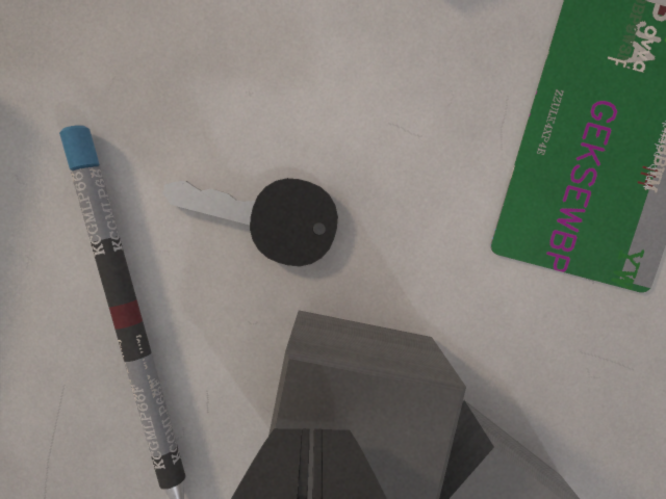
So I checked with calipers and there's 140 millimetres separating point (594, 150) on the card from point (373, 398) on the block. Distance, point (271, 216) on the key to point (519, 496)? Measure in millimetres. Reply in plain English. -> 143 mm
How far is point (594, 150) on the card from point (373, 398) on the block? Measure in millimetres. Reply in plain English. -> I get 140 mm.
